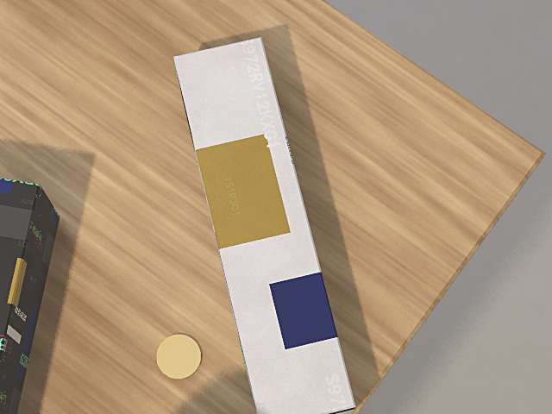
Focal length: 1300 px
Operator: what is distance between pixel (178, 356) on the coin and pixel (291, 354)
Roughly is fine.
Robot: Approximately 0.06 m
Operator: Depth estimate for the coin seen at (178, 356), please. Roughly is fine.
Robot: Approximately 0.63 m
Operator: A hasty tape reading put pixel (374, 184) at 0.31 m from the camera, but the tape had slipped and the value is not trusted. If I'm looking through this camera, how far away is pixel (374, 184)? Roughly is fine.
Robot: Approximately 0.65 m
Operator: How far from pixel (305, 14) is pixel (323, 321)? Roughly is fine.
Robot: Approximately 0.17 m
